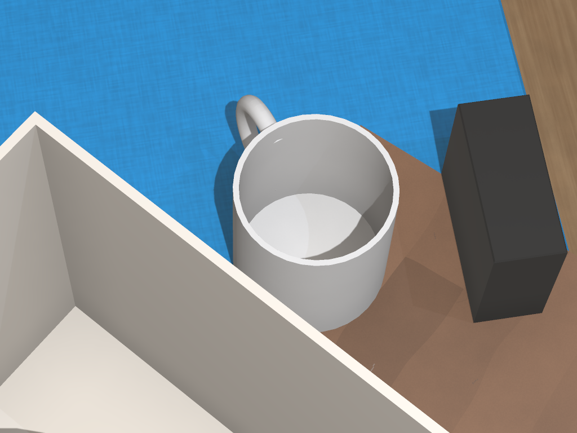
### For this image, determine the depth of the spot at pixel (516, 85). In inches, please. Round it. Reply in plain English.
The camera is 42 inches from the spot at pixel (516, 85).

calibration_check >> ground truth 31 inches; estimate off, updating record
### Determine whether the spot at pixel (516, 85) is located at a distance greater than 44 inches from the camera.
Nope.

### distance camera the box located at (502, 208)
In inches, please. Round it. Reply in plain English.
27 inches.

